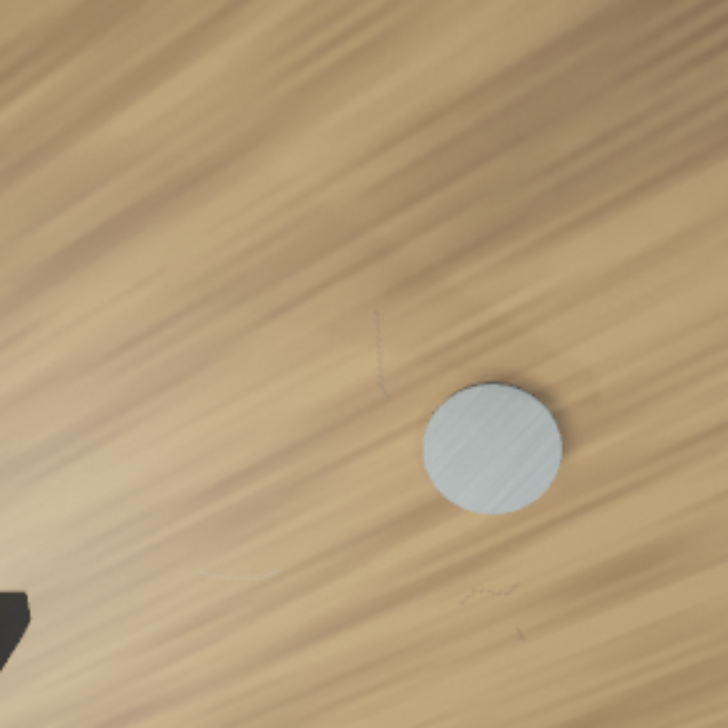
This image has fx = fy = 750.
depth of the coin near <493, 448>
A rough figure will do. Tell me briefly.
In camera coordinates, the coin near <493, 448> has a depth of 0.12 m.
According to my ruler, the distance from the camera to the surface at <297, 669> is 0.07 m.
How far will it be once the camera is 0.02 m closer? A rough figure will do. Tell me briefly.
That comes to 0.05 m.
